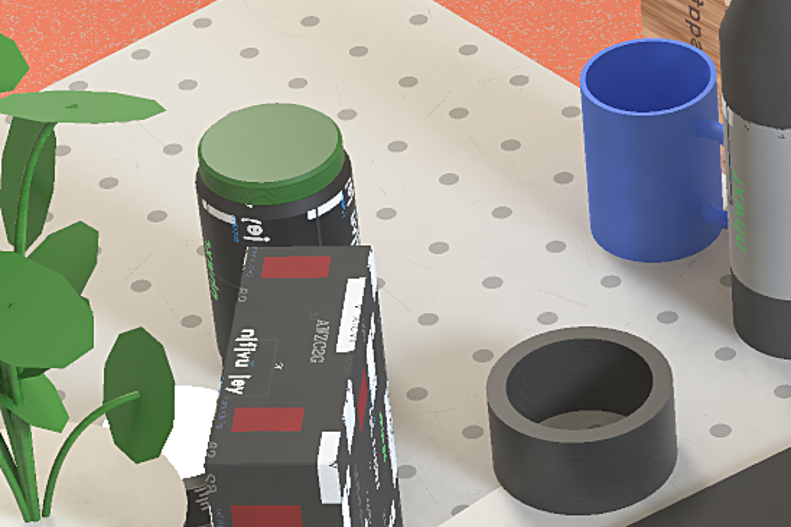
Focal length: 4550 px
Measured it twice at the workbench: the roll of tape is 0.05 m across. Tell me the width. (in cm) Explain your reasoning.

Actual span ≈ 5.0 cm, as given
There's nothing to calculate: the width is 5.0 cm.
